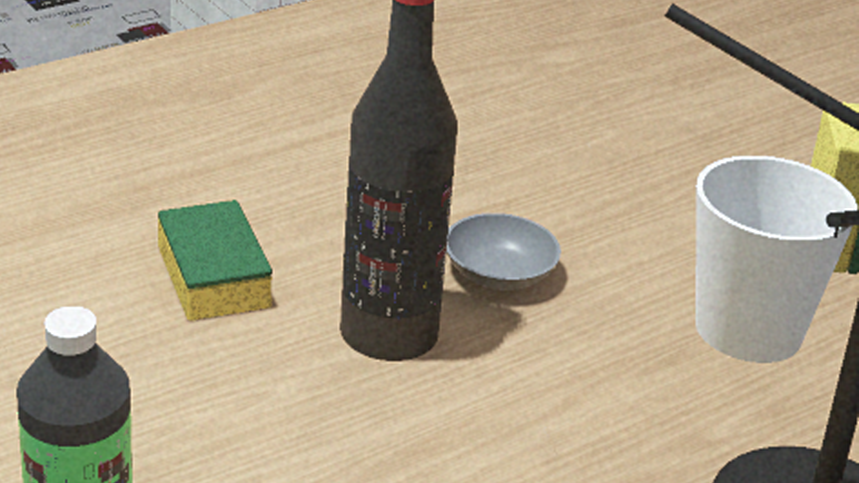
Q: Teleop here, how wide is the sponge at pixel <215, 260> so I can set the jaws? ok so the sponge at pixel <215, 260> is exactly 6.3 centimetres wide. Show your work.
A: Real span ≈ 6.3 cm, as given
Answer: 6.3 cm
